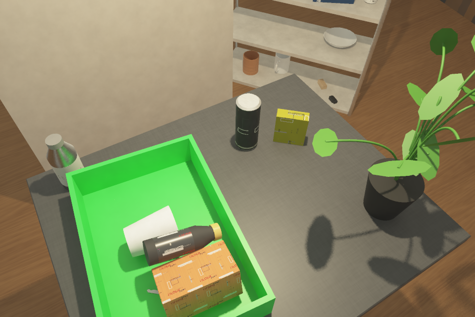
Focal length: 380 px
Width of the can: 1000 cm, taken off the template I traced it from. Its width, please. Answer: 1000 cm can't be right. It looks like about 5 cm.
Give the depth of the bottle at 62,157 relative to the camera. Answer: 72.1 cm or so.
